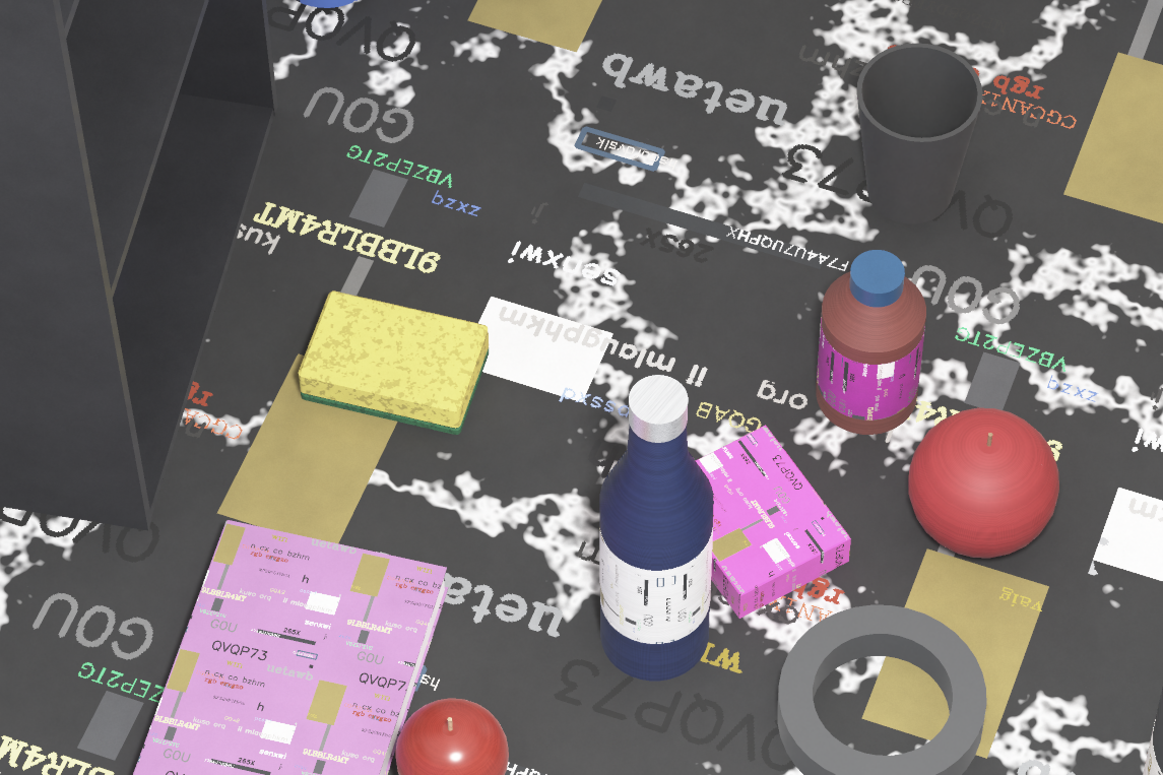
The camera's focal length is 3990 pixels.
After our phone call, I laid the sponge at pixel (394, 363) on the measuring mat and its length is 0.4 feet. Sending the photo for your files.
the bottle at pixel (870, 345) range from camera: 8.9 feet
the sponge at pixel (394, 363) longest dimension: 0.4 feet
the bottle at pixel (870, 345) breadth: 0.2 feet
